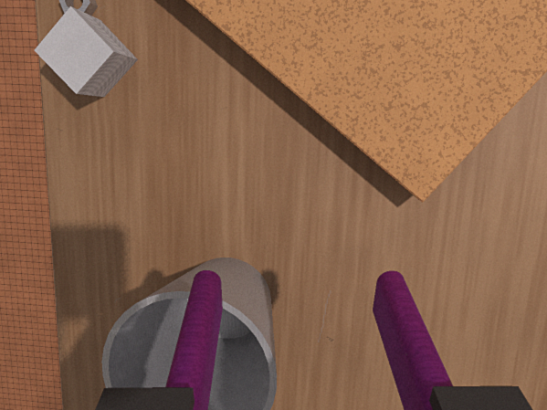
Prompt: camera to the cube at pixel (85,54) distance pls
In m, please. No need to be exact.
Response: 0.22

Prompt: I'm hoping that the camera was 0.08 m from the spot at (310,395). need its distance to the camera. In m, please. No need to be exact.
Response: 0.28

